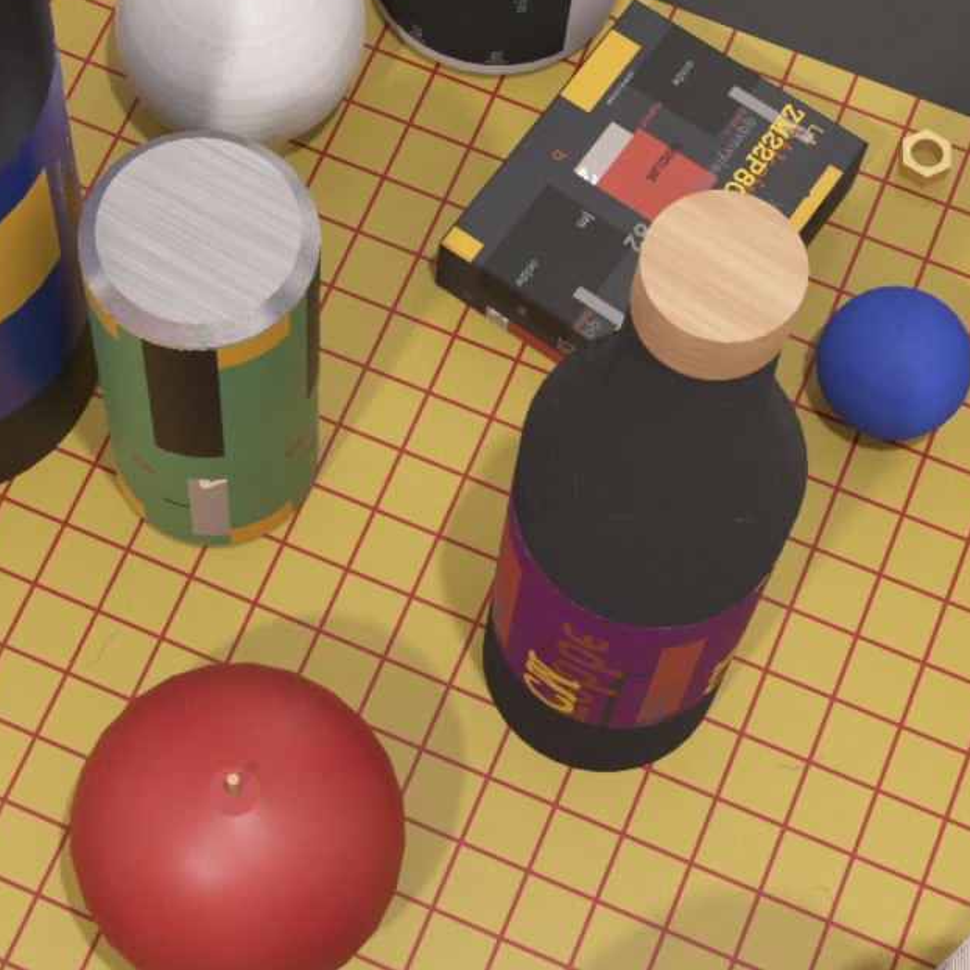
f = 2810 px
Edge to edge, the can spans 5.1 cm.
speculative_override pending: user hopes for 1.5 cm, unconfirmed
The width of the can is 5.1 cm.
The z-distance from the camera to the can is 60.2 cm.
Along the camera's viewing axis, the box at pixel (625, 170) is 73.6 cm out.
